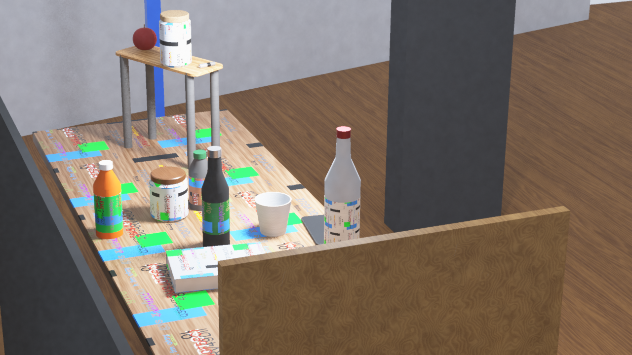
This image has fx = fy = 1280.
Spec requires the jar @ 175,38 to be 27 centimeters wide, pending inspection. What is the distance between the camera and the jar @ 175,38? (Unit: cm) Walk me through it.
True size ~ 7.8 cm
Edge pixels: (159, 39), (191, 38)
Size in pixels = sqrt((191 - 159)**2 + (39 - 38)**2) = 32 px
Distance from the camera = focal length * true size / size in pixels = 1280 * 7.8 / 32 = 312.0 cm
